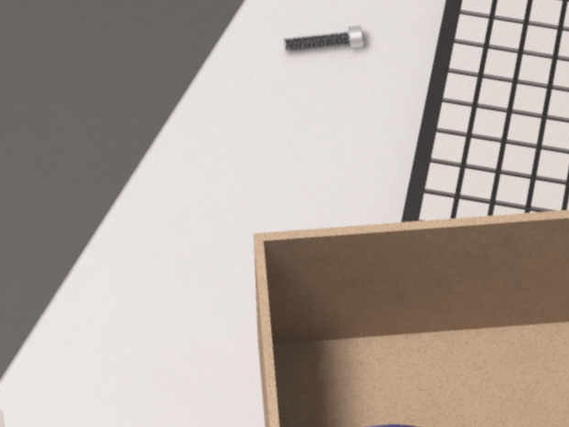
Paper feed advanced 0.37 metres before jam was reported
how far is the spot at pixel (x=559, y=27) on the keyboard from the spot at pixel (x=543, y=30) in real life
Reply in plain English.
A straight line from the spot at pixel (x=559, y=27) on the keyboard to the spot at pixel (x=543, y=30) would be 0.01 metres long.
